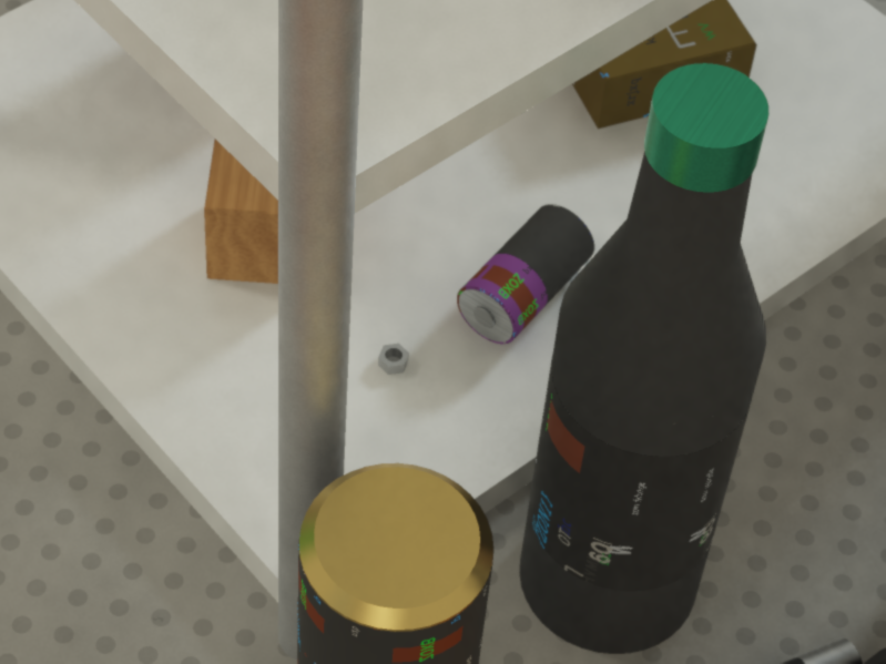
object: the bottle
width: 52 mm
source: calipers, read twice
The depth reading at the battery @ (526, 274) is 693 mm.
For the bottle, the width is 52 mm.
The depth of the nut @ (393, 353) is 698 mm.
